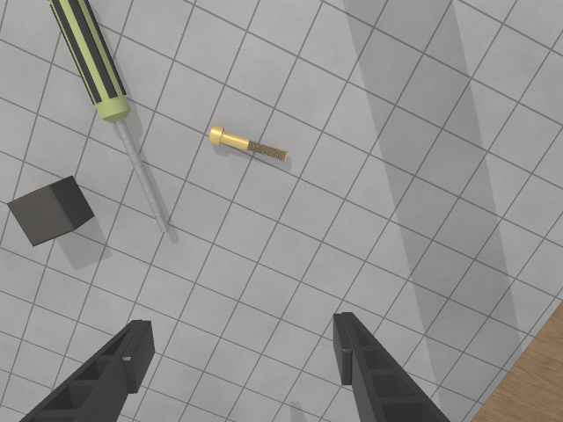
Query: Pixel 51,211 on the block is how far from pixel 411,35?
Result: 18.7 cm
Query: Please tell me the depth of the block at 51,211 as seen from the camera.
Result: 20.2 cm
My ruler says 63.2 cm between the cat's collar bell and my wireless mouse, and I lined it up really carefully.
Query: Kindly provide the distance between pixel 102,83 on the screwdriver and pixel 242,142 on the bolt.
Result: 6.8 cm
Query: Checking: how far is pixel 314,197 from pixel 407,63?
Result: 7.8 cm
